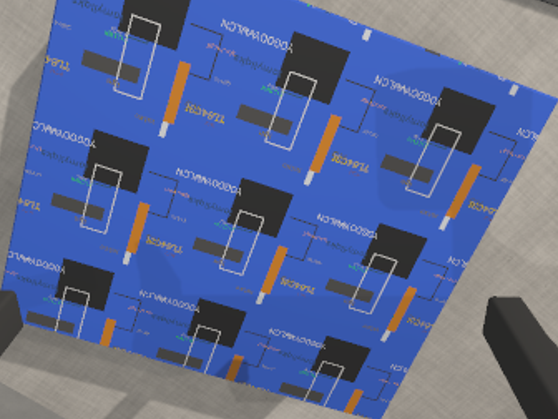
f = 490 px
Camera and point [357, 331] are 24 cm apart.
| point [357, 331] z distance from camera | 24 cm |
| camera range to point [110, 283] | 23 cm |
